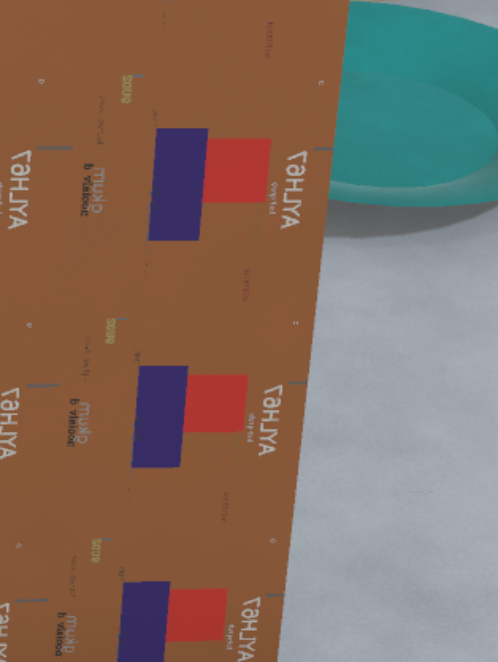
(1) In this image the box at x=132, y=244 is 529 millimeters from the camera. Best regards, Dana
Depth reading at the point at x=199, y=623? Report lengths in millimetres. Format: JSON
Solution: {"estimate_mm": 580}
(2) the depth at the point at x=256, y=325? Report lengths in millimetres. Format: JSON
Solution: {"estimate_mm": 543}
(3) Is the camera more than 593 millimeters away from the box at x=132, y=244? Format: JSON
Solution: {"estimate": false}
